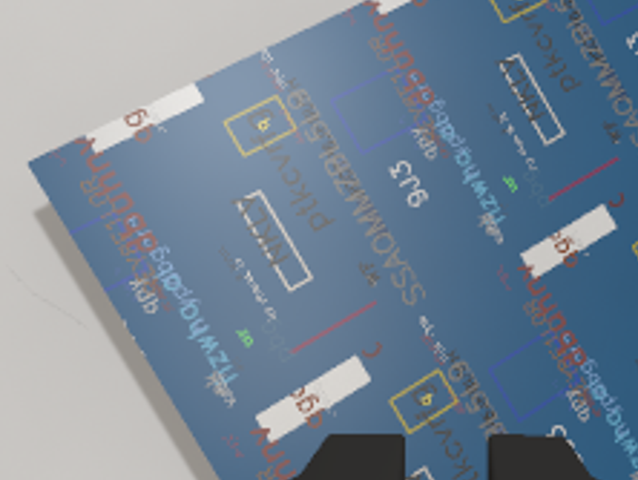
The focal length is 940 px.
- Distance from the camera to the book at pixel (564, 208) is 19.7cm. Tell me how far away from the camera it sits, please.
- 19.7cm.
